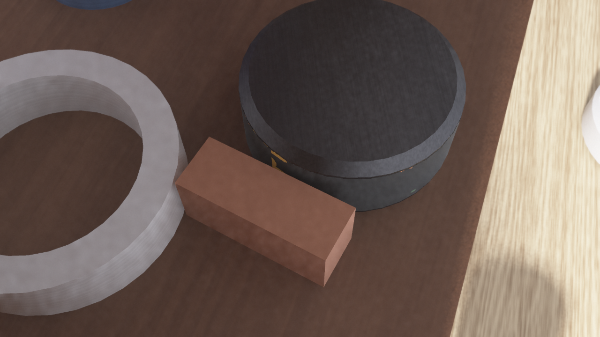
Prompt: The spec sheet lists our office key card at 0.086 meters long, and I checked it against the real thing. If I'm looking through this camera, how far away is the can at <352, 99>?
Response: Approximately 0.231 meters.

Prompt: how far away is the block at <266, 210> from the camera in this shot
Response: Approximately 0.22 meters.

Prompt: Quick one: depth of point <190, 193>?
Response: Approximately 0.226 meters.

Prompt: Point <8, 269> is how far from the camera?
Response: Approximately 0.212 meters.

